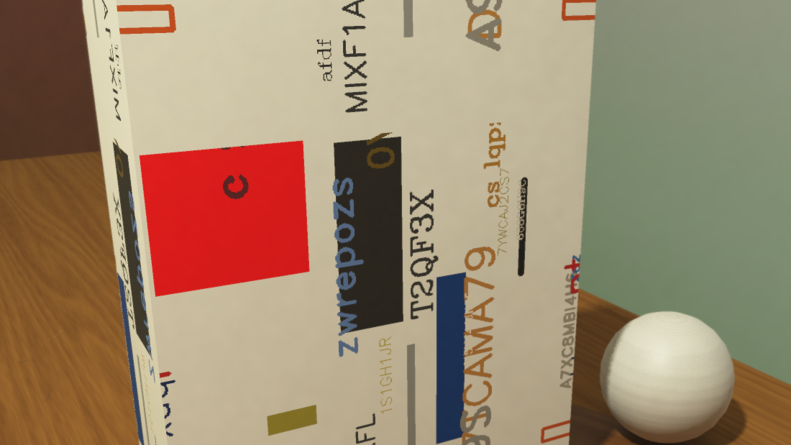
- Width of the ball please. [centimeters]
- 5.5 centimetres
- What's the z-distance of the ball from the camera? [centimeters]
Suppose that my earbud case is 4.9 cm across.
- 36.4 centimetres
